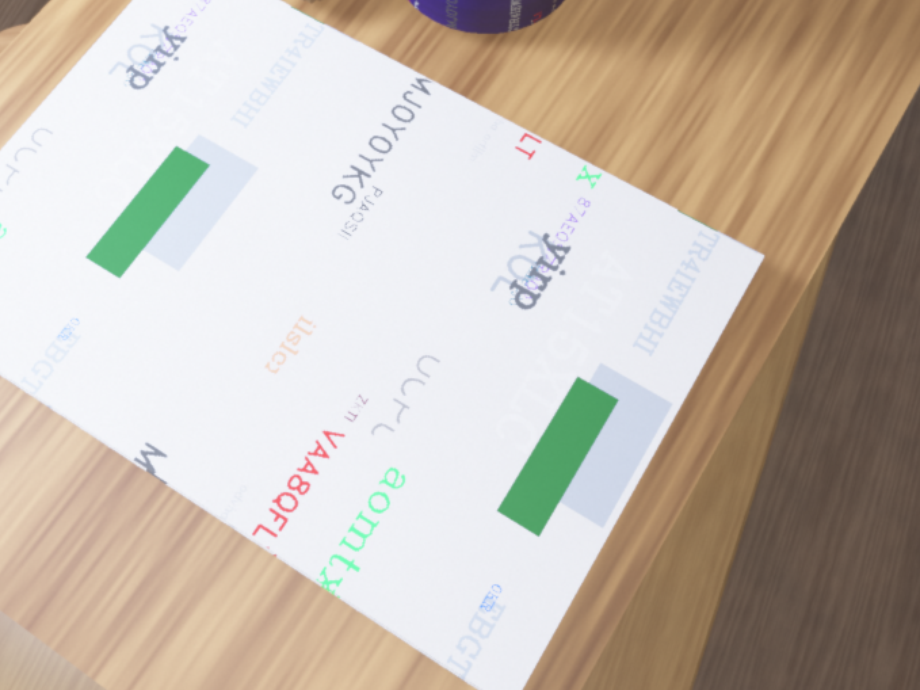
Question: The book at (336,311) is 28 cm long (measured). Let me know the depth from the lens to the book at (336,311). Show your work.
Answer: True span ~ 28.0 cm, as given
Opposite edges: (15, 135), (636, 482)
Apparent span = sqrt((636 - 15)**2 + (482 - 135)**2) = 711 px
Focal length ~ 1070 px
Depth = focal length * true span / apparent span = 1070 * 28.0 / 711 = 42.1 cm
